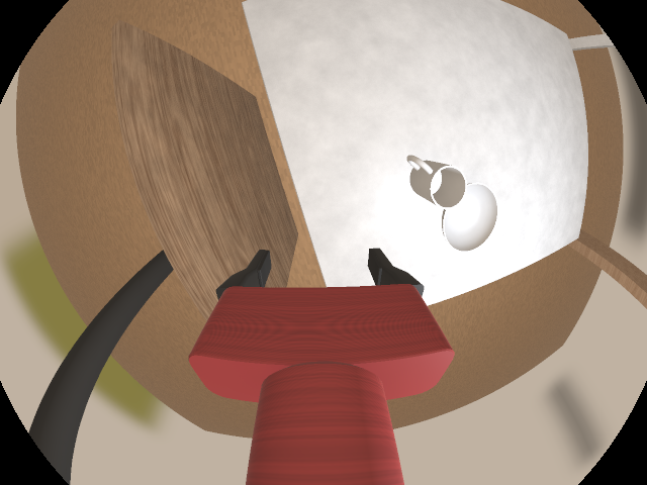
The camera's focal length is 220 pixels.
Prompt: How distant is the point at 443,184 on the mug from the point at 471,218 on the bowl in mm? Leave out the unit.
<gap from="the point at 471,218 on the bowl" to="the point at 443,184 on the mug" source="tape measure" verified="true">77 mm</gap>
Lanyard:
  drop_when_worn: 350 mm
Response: 77

